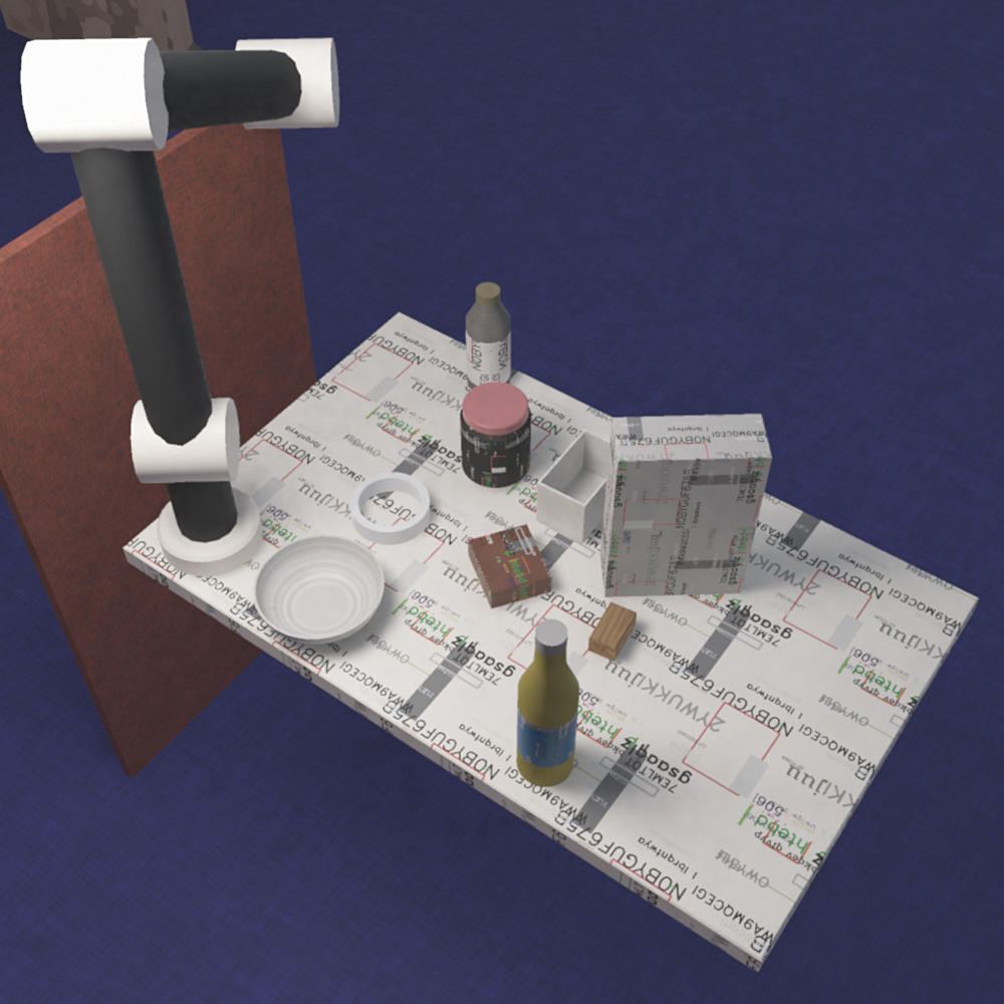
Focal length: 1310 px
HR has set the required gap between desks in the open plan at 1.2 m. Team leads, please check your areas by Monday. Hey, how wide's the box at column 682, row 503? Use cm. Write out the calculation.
Depth ≈ 140.2 cm
Edges: (604, 507), (761, 503)
Apparent size = √((761 − 604)² + (507 − 503)²) = 157 px
Physical size = depth × apparent size / focal length = 140.2 × 157 / 1310 = 16.8 cm
